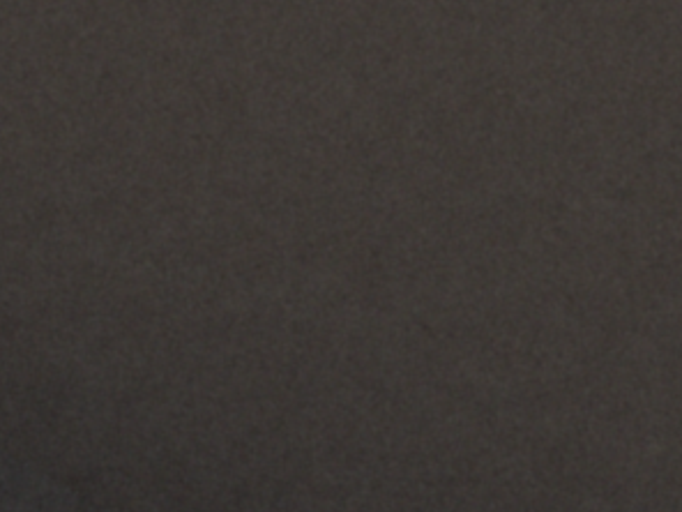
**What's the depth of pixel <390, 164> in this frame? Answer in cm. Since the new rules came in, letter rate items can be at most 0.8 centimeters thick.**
38.6 cm.

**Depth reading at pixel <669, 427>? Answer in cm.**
35.4 cm.

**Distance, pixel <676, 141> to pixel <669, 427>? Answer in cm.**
4.6 cm.

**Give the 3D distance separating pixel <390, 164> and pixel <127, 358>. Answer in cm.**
9.7 cm.

